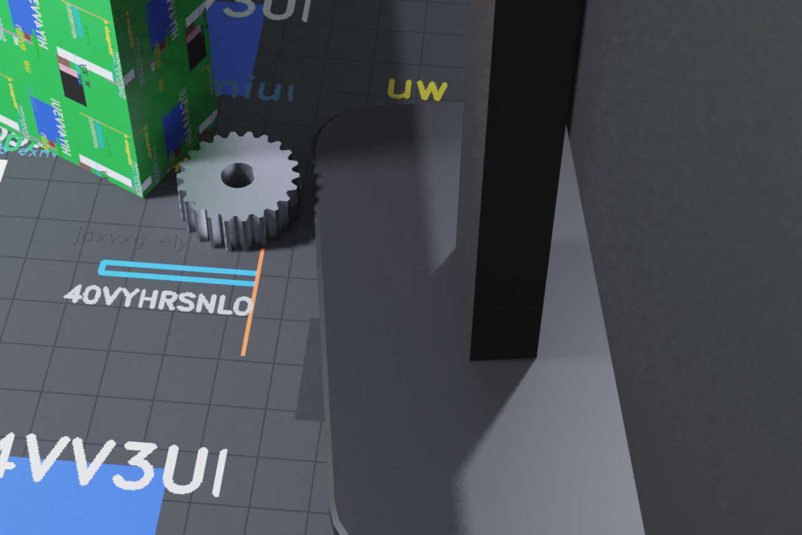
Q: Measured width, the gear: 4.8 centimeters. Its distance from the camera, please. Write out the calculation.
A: Actual span ≈ 4.8 cm (from the question)
Opposite edges: (179, 195), (300, 188)
Span in pixels = sqrt((300 - 179)^2 + (195 - 188)^2) = 121 px
Focal length ≈ 1610 px
Depth = focal length * actual span / span in pixels = 1610 * 4.8 / 121 = 63.9 cm
